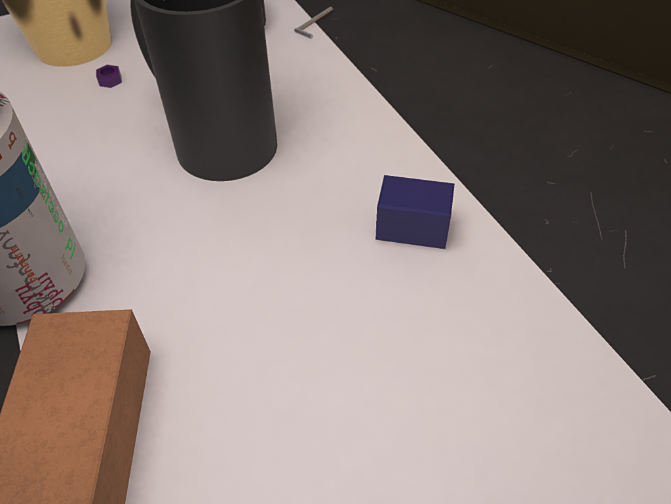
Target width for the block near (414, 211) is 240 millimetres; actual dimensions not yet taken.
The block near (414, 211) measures 39 millimetres across.
